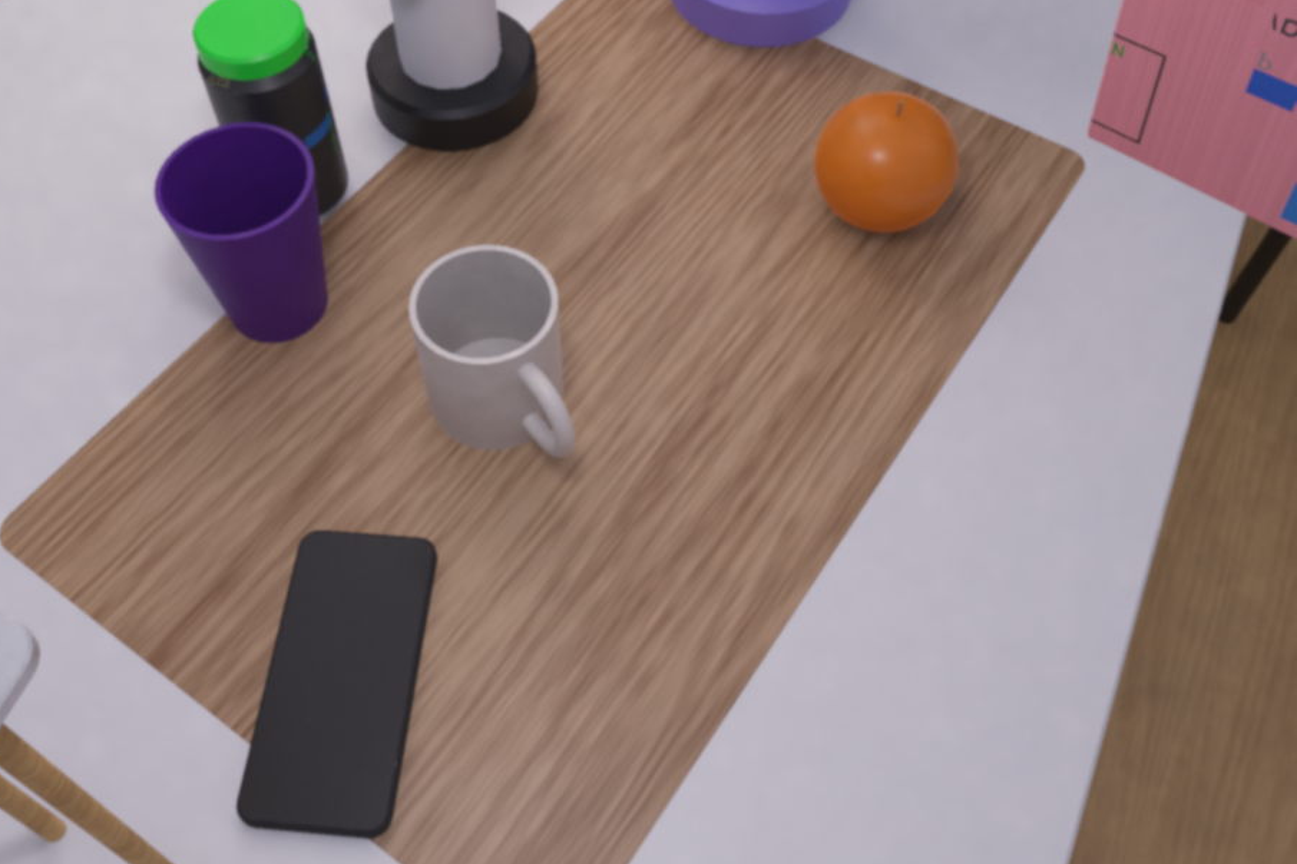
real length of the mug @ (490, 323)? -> Around 104 mm, longest side.
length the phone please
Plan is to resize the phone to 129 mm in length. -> It measures roughly 141 mm.
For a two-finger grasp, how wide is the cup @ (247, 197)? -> My estimate is 73 mm.
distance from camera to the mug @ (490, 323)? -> Its depth is about 678 mm.
